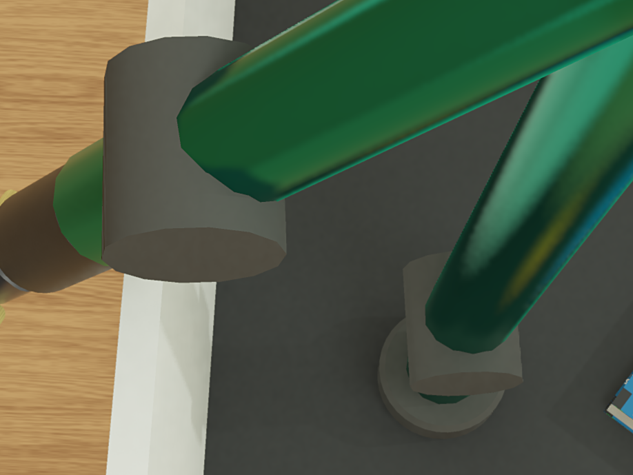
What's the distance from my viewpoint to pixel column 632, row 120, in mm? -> 475 mm
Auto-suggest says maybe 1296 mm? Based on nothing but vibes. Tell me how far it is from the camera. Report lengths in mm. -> 475 mm
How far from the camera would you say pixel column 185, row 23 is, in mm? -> 738 mm
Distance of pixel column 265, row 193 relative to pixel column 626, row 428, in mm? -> 572 mm
